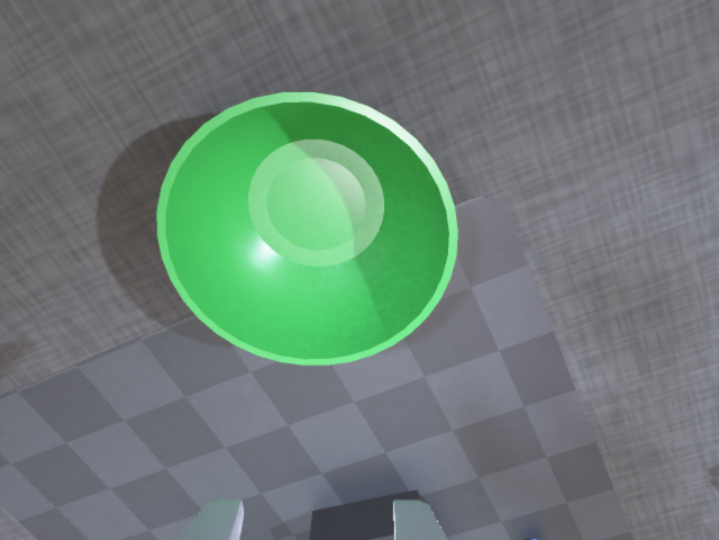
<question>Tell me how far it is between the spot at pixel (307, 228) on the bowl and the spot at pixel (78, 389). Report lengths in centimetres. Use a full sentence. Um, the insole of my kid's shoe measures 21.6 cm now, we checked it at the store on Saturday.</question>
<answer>The straight-line distance between the spot at pixel (307, 228) on the bowl and the spot at pixel (78, 389) is 14.9 cm.</answer>
